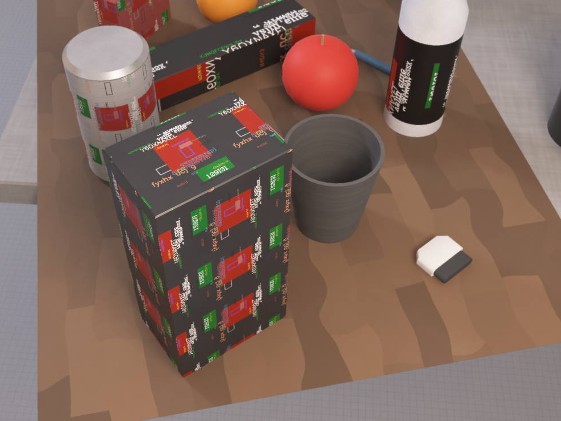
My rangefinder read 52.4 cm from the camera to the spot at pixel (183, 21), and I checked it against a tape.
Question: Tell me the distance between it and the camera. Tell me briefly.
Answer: 52.4 cm, going by the figure you gave.

